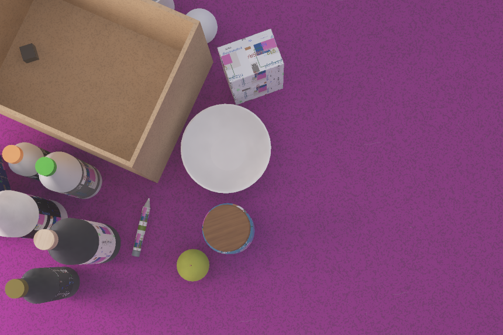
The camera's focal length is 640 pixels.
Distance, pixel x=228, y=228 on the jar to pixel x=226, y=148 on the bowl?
I'd say 196mm.
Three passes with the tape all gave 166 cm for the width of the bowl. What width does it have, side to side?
About 166mm, going by the photo. Is 166 cm a typo?
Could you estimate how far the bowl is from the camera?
I'd estimate 1235mm.
